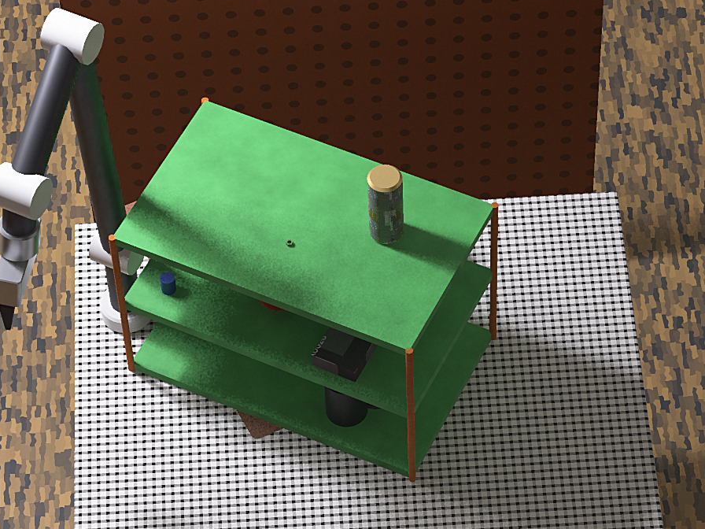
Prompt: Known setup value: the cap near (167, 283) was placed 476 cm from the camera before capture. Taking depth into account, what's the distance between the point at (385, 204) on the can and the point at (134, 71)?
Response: 95 cm.

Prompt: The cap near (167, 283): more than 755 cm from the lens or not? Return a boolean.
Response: False

